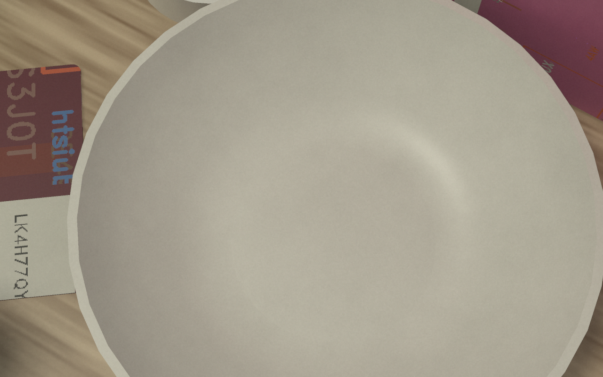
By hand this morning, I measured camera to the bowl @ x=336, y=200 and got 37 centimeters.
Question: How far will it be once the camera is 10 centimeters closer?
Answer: 27 centimeters.

